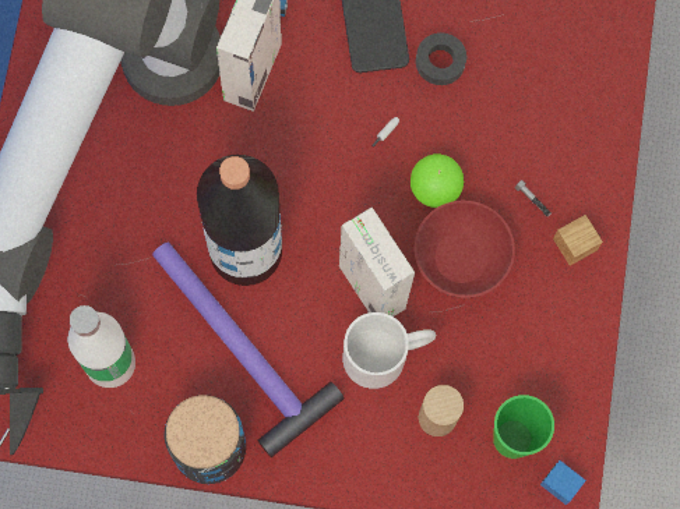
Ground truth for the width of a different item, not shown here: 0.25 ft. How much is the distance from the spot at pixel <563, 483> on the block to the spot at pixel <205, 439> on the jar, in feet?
1.4 ft
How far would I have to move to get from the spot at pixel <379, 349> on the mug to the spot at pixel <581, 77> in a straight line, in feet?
1.4 ft
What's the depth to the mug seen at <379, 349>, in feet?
6.3 ft
